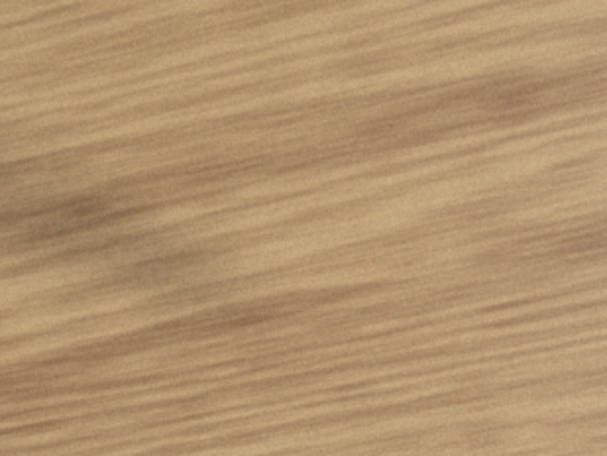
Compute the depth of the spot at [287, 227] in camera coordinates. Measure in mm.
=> The spot at [287, 227] sits about 164 millimeters away.
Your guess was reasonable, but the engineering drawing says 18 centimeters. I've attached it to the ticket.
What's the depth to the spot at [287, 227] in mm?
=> Depth: 180 millimeters.
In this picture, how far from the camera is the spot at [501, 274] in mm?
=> The camera is 182 millimeters from the spot at [501, 274].
